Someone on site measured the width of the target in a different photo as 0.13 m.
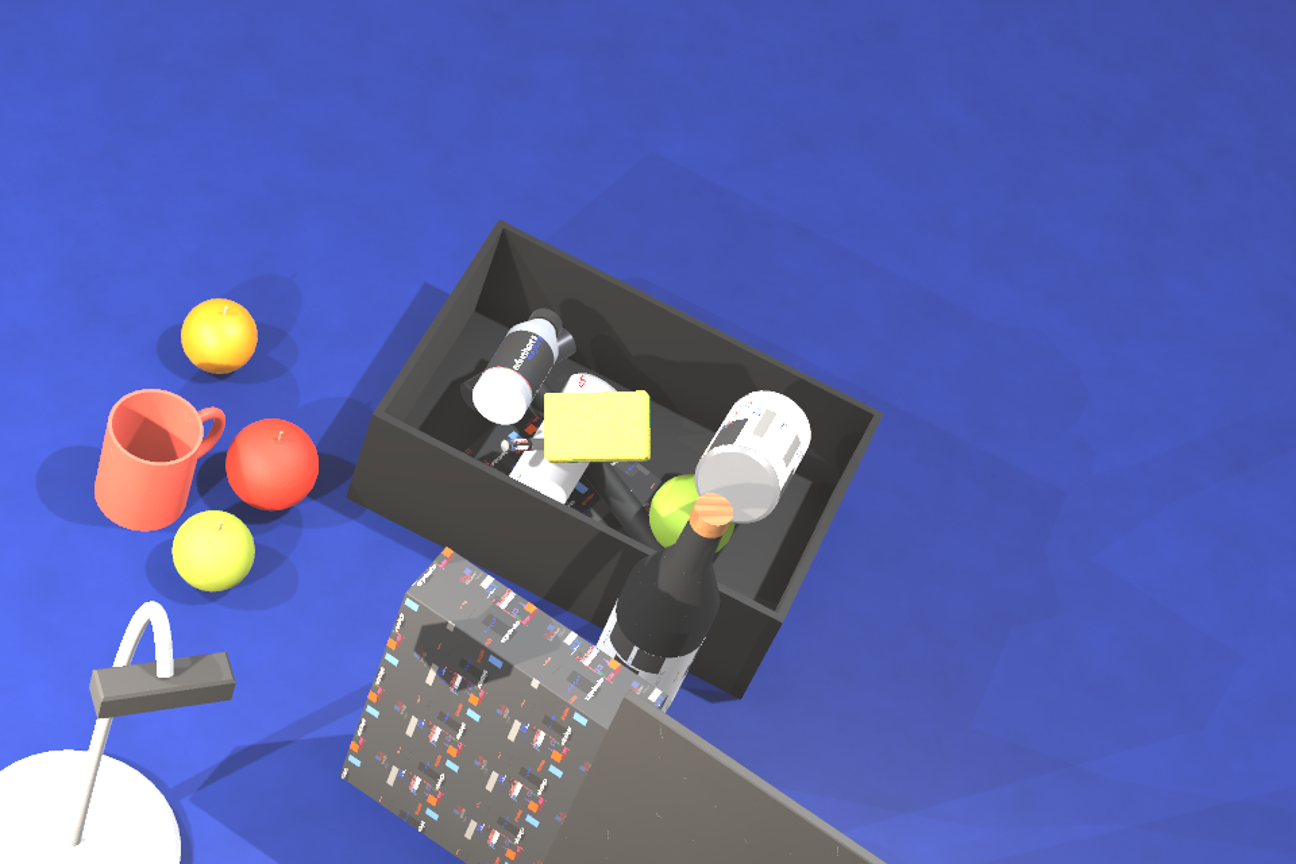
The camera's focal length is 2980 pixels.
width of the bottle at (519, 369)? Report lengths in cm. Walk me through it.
Depth ~ 253.8 cm
Edges: (497, 351), (543, 379)
Size in the image = sqrt((543 - 497)**2 + (379 - 351)**2) = 54 px
Real size = depth * size in the image / focal length = 253.8 * 54 / 2980 = 4.6 cm
